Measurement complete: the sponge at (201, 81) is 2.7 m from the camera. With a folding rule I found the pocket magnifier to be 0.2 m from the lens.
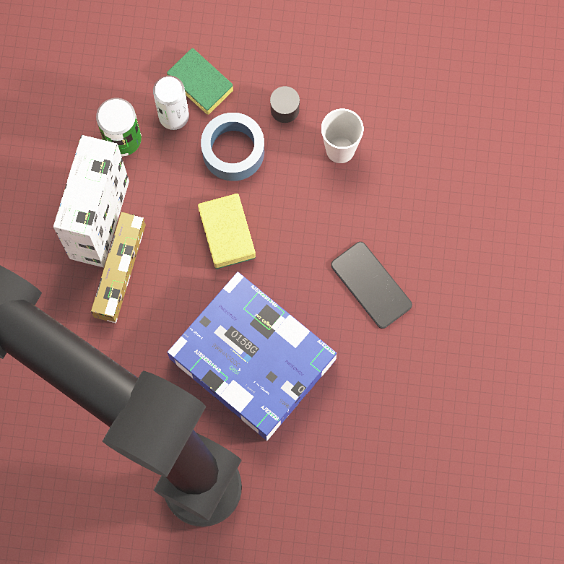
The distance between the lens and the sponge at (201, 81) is 2.7 m.
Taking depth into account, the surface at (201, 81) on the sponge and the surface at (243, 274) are 0.33 m apart.
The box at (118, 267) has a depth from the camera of 2.61 m.
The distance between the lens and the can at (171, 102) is 2.59 m.
